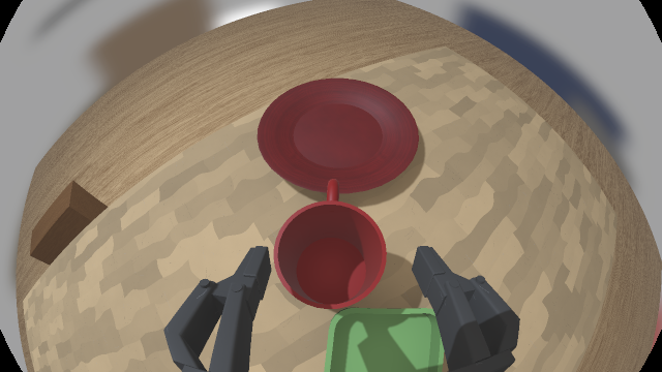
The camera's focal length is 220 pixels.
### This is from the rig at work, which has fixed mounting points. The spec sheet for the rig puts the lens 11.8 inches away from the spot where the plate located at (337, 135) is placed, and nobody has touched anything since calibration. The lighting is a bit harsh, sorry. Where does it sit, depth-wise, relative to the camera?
11.8 inches

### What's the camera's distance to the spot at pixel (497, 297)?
2.7 inches

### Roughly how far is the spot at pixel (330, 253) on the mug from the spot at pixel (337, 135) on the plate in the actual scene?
6.2 inches

